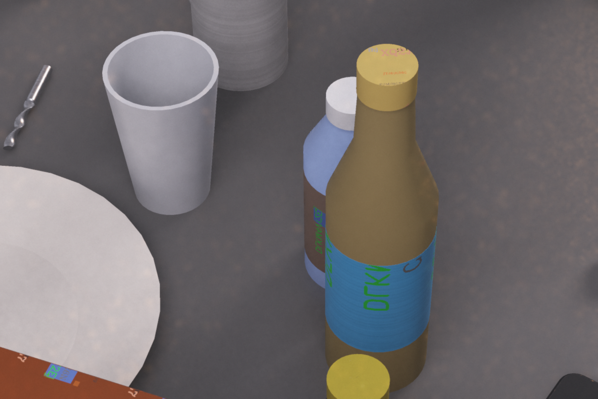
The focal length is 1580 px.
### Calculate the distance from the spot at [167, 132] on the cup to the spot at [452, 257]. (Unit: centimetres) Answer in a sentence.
It comes to 19.4 centimeters.

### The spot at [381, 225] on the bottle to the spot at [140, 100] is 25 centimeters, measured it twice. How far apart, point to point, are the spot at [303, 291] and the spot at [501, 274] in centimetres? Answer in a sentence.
I get 12.3 centimeters.

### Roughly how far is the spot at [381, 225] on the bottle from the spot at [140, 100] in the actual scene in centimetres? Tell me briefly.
According to the information above, 25 centimeters.

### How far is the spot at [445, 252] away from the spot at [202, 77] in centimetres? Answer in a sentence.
It comes to 18.7 centimeters.

